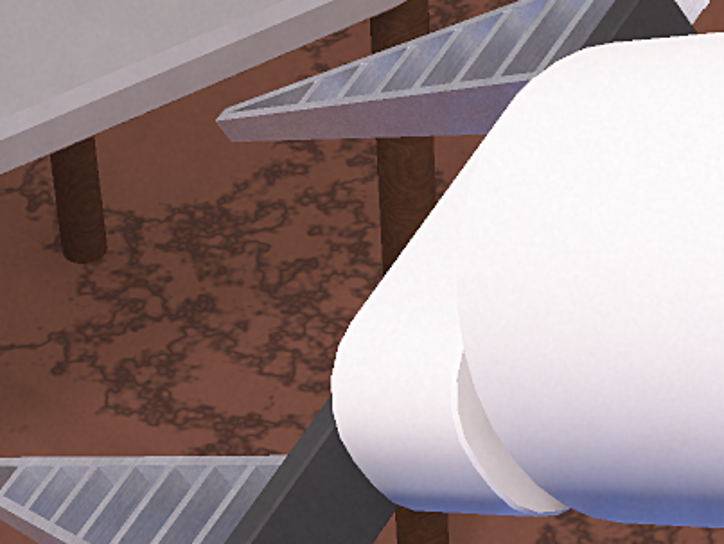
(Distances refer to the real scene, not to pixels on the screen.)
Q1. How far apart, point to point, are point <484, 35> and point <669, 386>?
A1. About 0.153m.

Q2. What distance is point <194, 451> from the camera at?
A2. About 2.007m.

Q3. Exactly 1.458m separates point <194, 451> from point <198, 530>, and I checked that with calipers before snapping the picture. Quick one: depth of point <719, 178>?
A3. About 0.472m.

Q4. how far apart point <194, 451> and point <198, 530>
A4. 1.458m.

